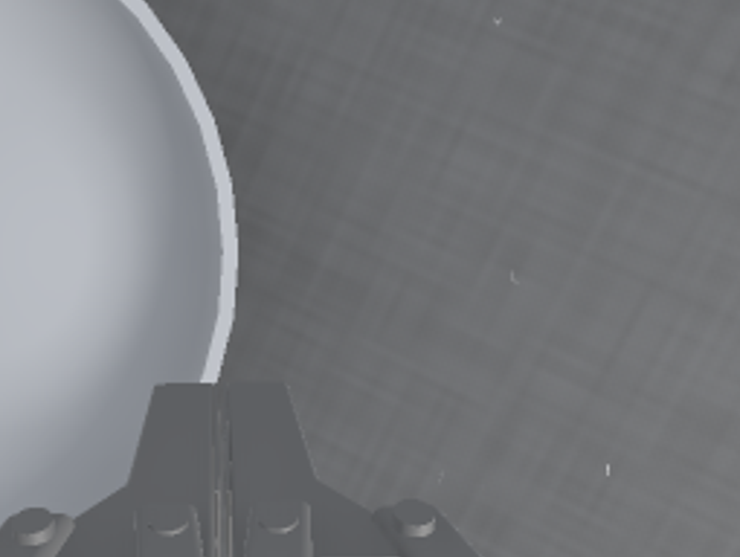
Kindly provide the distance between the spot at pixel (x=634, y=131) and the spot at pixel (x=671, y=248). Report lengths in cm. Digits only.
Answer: 2.5
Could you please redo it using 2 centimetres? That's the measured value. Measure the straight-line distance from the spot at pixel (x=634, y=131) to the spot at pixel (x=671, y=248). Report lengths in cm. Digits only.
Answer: 2
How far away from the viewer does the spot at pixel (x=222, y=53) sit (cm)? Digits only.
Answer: 15.1
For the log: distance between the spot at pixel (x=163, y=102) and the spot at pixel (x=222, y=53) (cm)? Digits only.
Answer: 2
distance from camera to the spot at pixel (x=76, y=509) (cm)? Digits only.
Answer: 14
